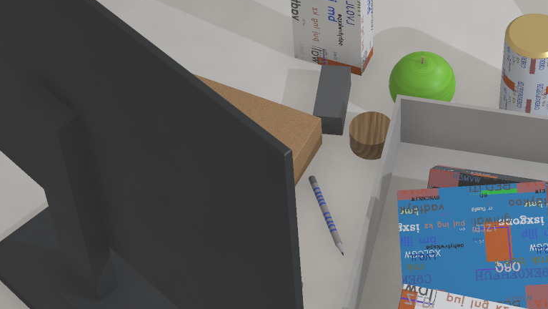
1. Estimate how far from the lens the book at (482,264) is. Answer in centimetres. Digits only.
150
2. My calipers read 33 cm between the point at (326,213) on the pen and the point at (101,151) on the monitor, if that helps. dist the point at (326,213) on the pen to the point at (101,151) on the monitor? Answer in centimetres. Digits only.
33
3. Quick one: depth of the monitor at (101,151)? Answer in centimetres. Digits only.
141
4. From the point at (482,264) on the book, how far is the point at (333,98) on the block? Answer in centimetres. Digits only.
31
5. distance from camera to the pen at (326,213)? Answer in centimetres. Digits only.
165
